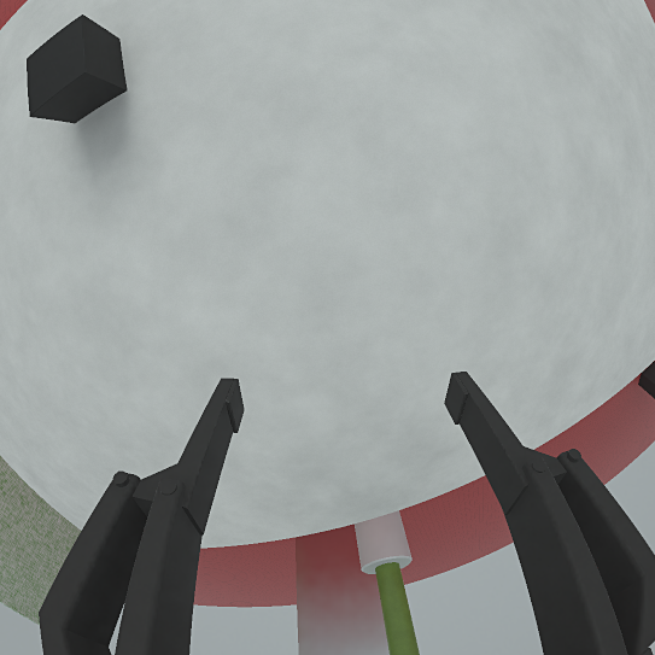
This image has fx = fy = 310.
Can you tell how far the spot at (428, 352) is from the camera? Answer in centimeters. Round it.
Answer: About 24 cm.
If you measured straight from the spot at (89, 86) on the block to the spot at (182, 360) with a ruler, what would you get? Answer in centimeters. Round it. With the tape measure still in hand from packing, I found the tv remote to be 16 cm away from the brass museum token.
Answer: About 21 cm.
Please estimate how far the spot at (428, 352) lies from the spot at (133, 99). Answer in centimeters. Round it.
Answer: About 30 cm.
